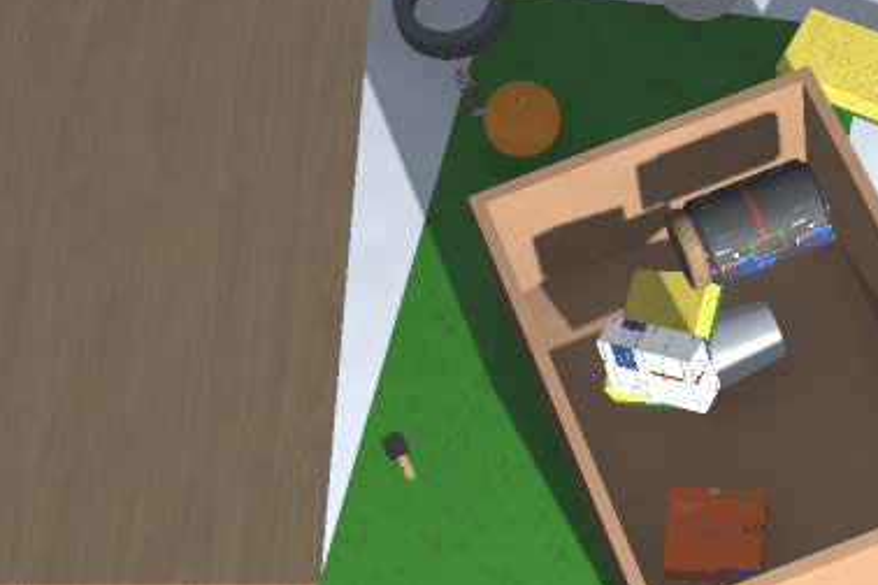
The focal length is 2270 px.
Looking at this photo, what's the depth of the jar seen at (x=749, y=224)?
1.79 meters.
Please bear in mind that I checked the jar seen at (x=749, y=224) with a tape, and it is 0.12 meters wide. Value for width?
0.12 meters.
